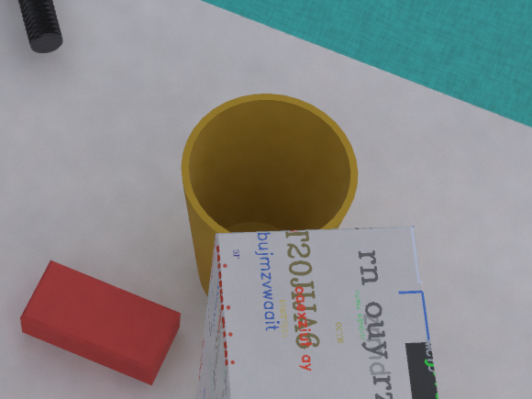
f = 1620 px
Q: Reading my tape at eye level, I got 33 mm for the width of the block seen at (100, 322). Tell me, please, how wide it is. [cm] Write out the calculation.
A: Actual size ≈ 3.3 cm, as given
Answer: 3.3 cm
